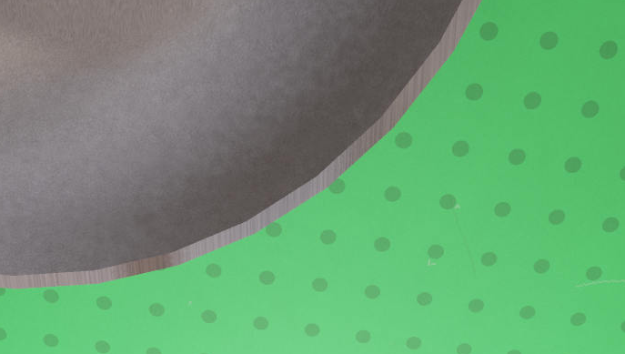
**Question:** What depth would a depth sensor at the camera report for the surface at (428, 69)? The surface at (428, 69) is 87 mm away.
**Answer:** 87 mm

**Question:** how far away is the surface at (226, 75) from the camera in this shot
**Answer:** 120 mm

